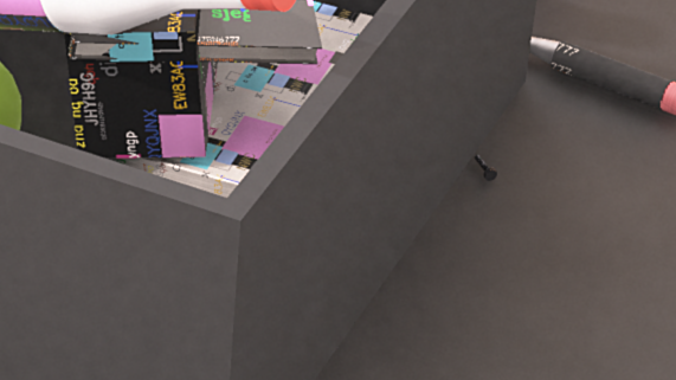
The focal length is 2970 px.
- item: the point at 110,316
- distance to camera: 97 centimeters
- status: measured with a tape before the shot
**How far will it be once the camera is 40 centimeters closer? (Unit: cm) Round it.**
57 centimeters

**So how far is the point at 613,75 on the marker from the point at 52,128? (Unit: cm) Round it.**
23 centimeters

